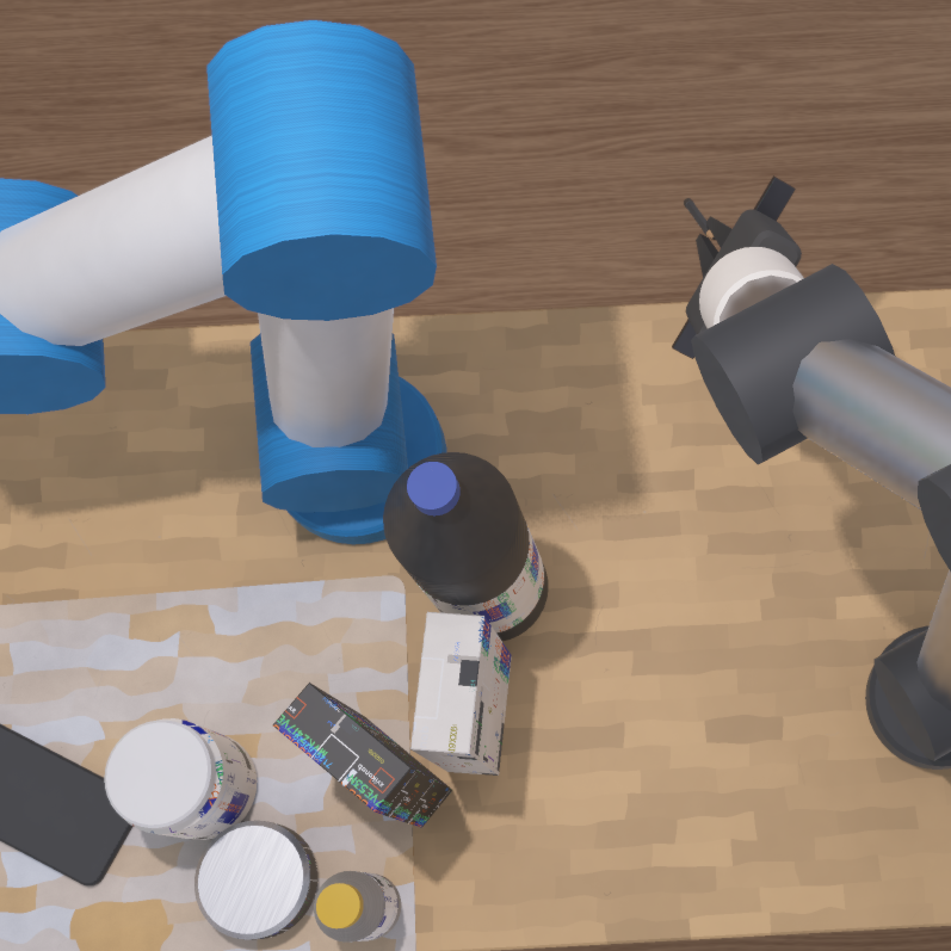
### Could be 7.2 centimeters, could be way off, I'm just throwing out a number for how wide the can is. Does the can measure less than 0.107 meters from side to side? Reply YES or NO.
YES

